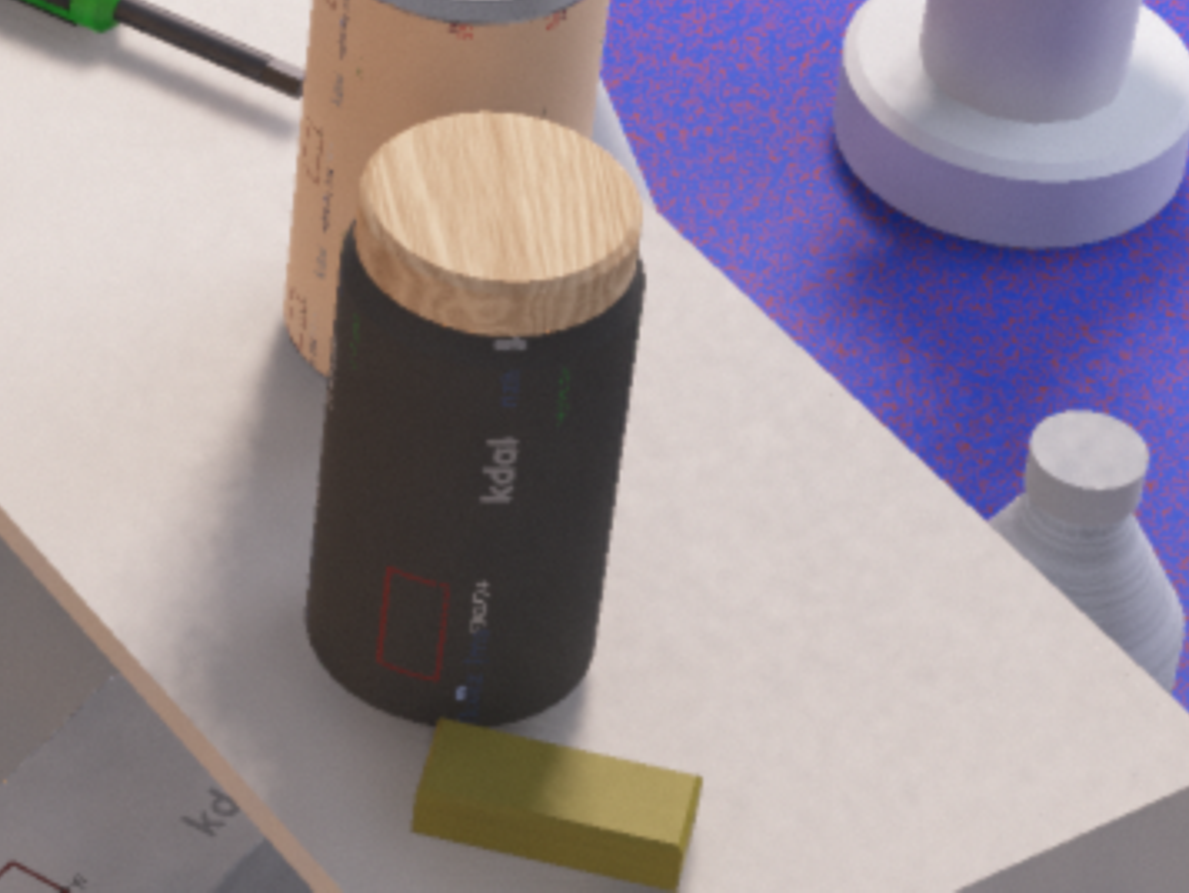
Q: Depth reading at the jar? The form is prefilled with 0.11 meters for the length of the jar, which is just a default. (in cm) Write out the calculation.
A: Actual size ≈ 13.6 cm
Opposite edges: (436, 722), (512, 114)
Apparent size = sqrt((512 - 436)^2 + (722 - 114)^2) = 613 px
Focal length ≈ 6210 px
Depth = focal length * actual size / apparent size = 6210 * 13.6 / 613 = 137.8 cm
